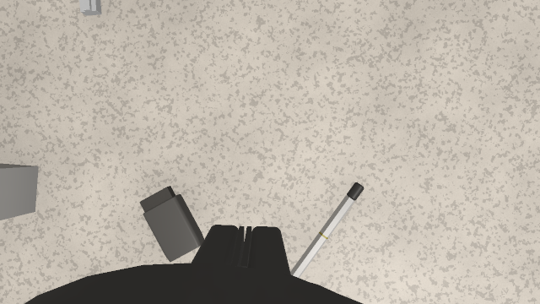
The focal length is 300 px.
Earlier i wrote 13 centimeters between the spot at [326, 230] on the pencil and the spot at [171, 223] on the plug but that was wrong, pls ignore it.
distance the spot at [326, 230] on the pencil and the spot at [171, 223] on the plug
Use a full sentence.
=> The 3D distance between the spot at [326, 230] on the pencil and the spot at [171, 223] on the plug comes to 10.9 centimeters.
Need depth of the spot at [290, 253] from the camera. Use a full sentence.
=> The spot at [290, 253] has a depth from the camera of 22.4 centimeters.
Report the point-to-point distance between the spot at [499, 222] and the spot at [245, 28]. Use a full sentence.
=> A string stretched from the spot at [499, 222] to the spot at [245, 28] would measure 23.3 centimeters.
